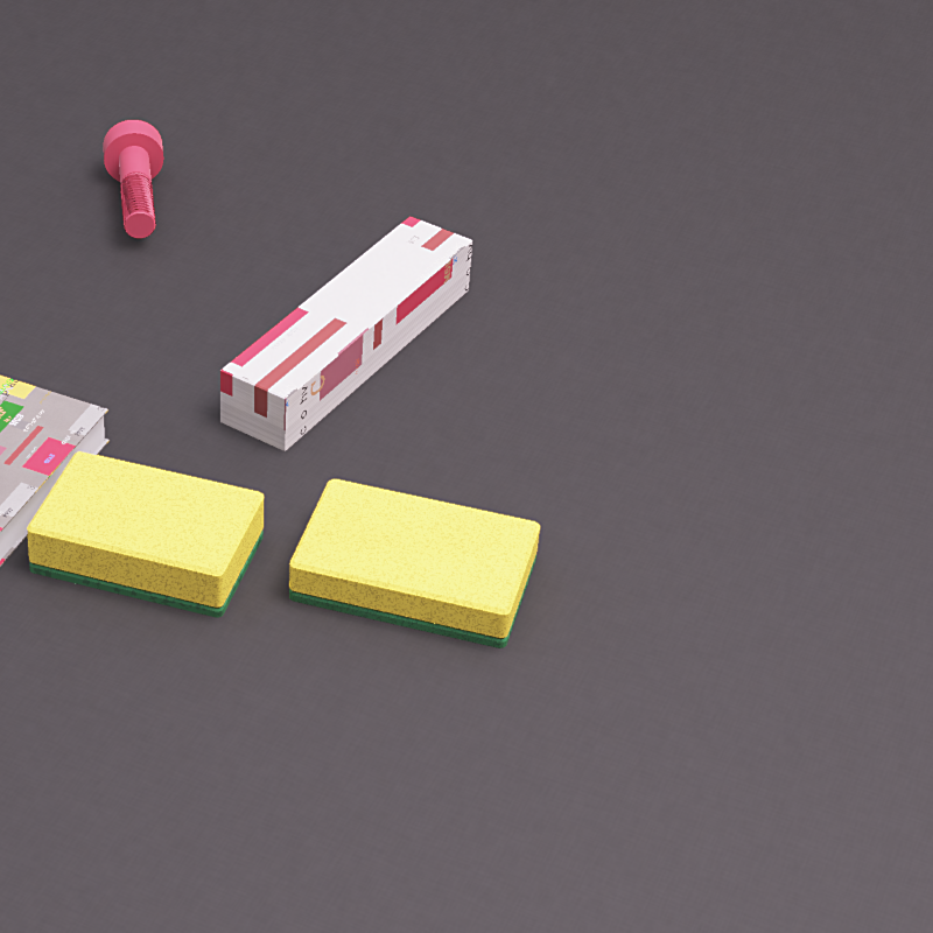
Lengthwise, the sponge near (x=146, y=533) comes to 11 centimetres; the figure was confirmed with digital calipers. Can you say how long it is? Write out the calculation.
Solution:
Real size = 11.0 cm, as given
Answer: 11.0 cm
